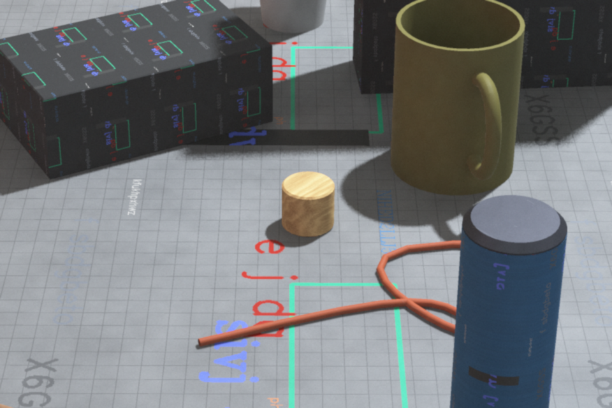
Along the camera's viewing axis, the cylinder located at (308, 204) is 1073 mm out.
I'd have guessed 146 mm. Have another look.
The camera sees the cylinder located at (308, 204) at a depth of 1073 mm.
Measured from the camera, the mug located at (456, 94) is 1092 mm away.
